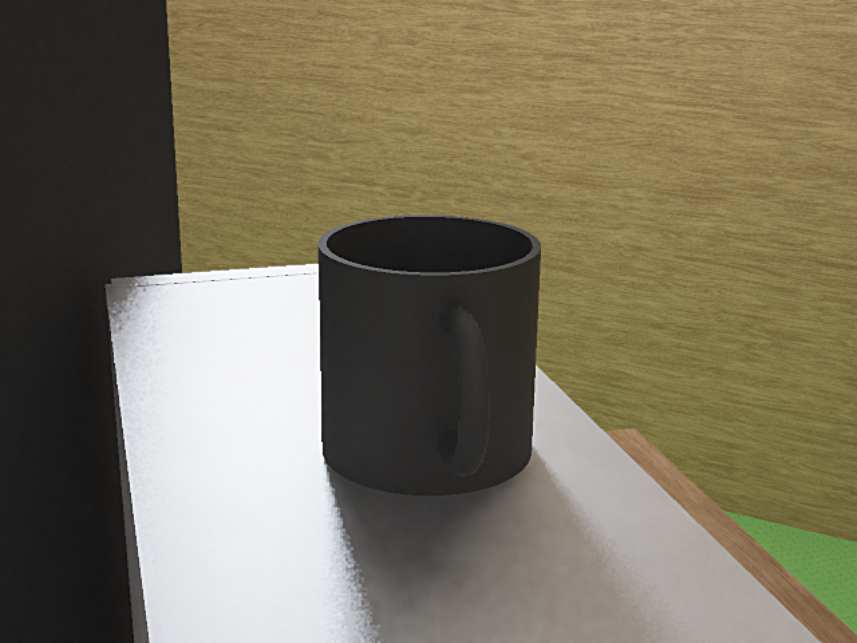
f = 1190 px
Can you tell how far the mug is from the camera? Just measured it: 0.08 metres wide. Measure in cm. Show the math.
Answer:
Actual span = 8.0 cm (given)
Opposite edges: (320, 354), (536, 354)
Apparent span = 536 - 320 = 216 px
Distance from the camera = focal length * actual span / apparent span = 1190 * 8.0 / 216 = 44.1 cm
